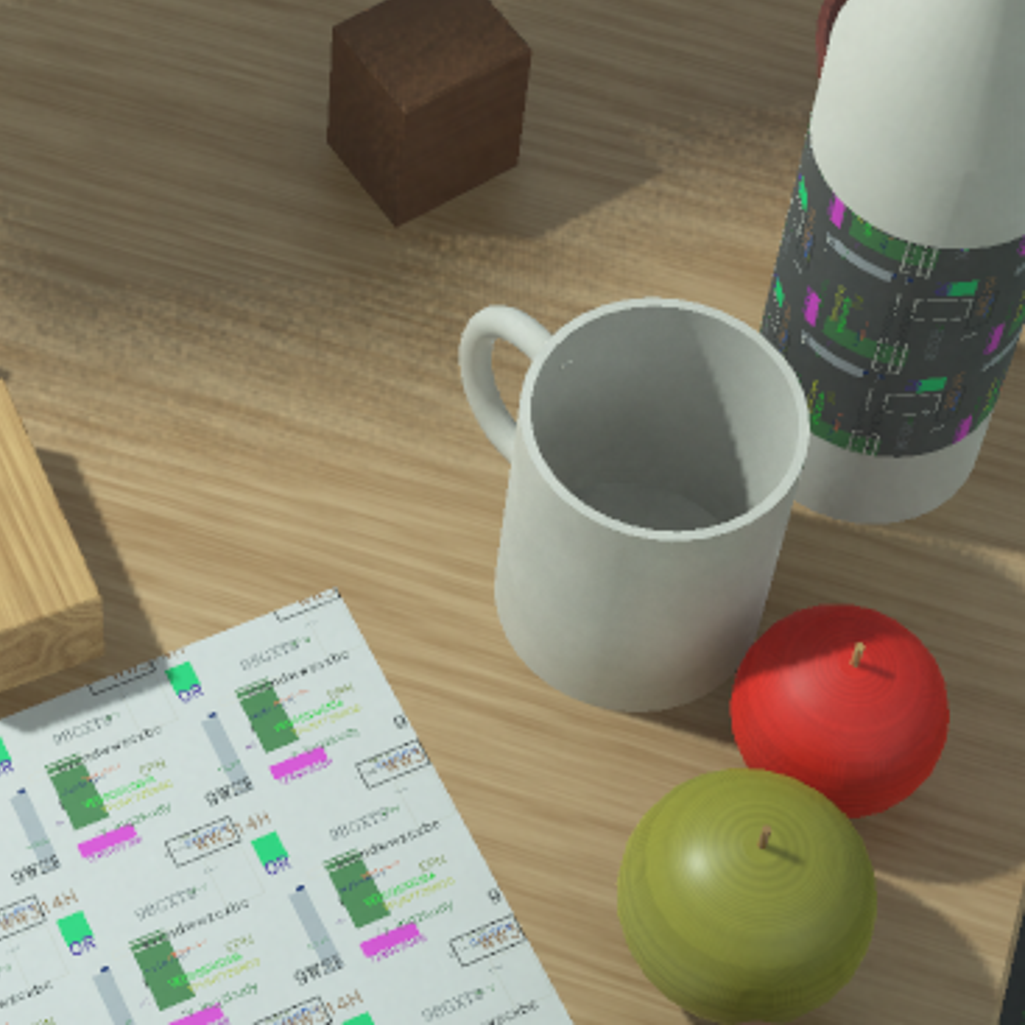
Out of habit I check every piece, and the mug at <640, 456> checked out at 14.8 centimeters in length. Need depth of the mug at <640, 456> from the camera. 123.5 centimeters
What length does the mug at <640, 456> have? 14.8 centimeters
